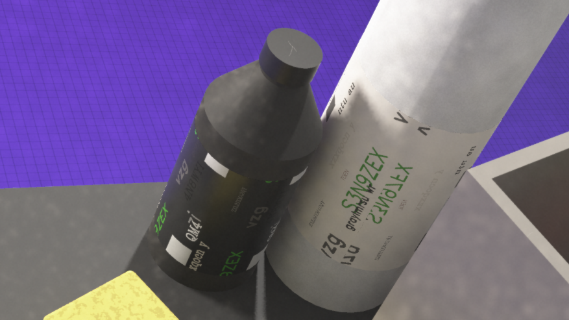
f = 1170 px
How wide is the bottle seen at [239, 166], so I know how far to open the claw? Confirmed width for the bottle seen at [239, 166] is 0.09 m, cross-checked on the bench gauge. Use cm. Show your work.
Actual size = 9.0 cm (from the question)
There's nothing to calculate: the width is 9.0 cm.
